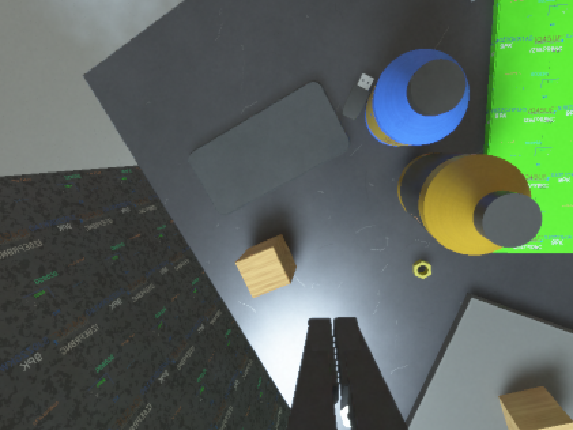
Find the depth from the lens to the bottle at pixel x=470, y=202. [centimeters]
18.5
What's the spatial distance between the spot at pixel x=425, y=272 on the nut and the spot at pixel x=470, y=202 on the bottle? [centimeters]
15.7
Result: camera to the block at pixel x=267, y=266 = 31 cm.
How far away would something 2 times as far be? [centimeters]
62
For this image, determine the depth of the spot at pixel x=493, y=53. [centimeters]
27.5
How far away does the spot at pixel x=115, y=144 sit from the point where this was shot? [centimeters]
106.3
